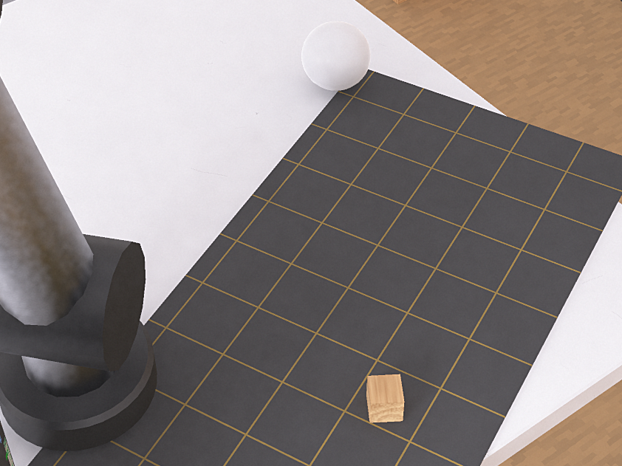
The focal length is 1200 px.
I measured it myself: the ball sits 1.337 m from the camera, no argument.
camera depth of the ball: 1.337 m
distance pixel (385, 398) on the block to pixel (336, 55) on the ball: 0.436 m
